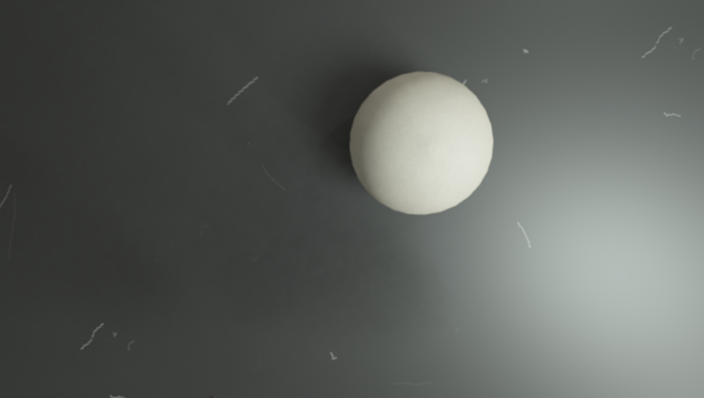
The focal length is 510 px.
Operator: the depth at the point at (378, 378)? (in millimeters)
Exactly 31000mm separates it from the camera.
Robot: That 31000mm doesn't fit this picture. I'd estimate 191mm.
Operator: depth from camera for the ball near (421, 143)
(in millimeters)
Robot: 134mm
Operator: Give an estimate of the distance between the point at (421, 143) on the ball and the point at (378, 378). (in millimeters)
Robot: 100mm
